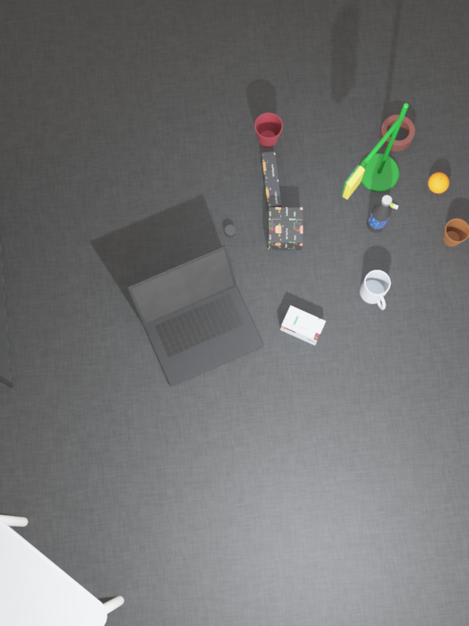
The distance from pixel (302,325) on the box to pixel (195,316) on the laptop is 0.3 meters.
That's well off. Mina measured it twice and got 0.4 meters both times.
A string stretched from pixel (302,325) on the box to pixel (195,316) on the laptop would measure 0.4 meters.
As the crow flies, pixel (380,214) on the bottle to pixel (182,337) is 0.8 meters.
